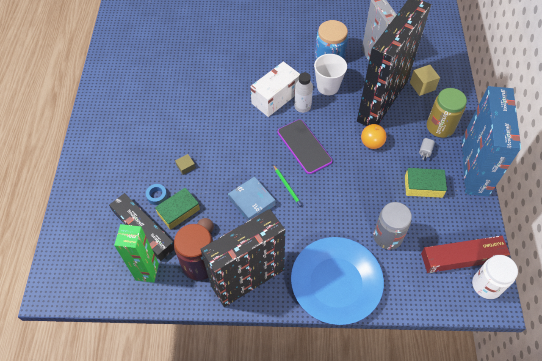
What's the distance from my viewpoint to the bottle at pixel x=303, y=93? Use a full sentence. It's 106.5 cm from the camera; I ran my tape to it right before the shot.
The distance from the camera to the bottle at pixel x=303, y=93 is 106.5 cm.
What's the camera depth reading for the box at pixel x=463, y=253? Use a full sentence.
The range from the camera to the box at pixel x=463, y=253 is 92.8 cm.
